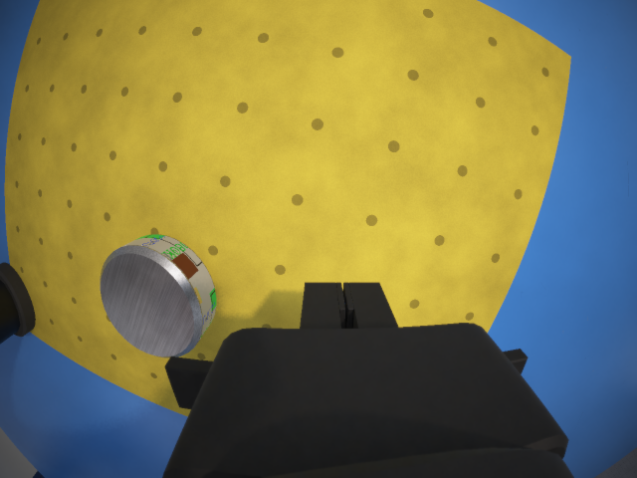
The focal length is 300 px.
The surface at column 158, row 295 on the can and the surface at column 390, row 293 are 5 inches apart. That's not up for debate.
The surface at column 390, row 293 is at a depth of 6.5 inches.
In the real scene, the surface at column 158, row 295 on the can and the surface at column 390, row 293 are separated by 5 inches, point to point.
